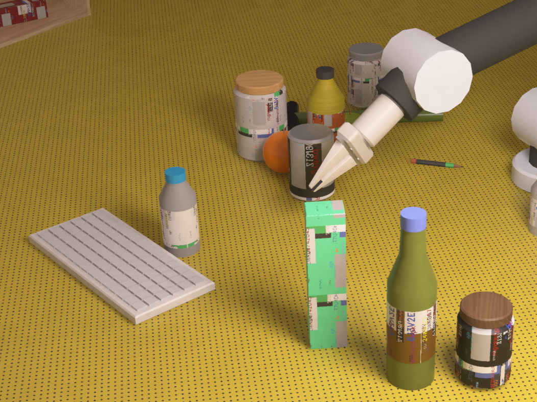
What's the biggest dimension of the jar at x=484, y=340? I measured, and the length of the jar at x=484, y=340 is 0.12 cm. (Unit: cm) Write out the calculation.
0.12 cm can't be right, so I'll go by the picture.
Distance ~ 133.8 cm
Edge pixels: (482, 389), (486, 291)
Span in pixels = sqrt((486 - 482)**2 + (389 - 291)**2) = 98 px
Focal length ~ 1100 px
Actual span = distance * span in pixels / focal length = 133.8 * 98 / 1100 = 11.9 cm
